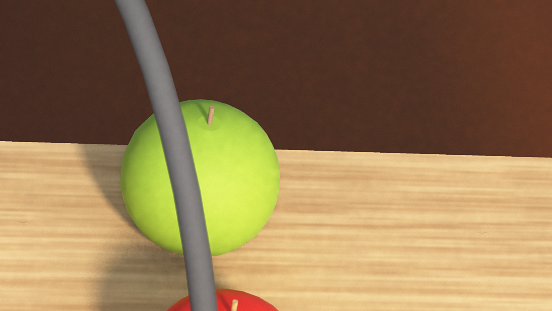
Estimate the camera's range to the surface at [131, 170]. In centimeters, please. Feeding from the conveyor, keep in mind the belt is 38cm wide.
Roughly 103.9cm.

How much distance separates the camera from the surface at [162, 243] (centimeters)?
Roughly 104.6cm.

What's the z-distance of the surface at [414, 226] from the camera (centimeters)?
Roughly 111.2cm.

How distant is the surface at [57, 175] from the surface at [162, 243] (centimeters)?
Roughly 8.6cm.

